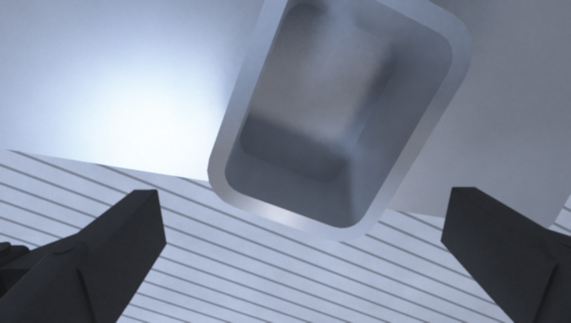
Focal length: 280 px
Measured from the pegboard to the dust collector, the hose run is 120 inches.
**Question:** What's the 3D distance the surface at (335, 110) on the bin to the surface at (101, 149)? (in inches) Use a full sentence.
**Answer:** The Euclidean distance from the surface at (335, 110) on the bin to the surface at (101, 149) measures 5.2 inches.

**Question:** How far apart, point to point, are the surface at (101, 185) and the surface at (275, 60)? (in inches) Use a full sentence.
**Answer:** The vector from the surface at (101, 185) to the surface at (275, 60) has a length of 4.9 inches.

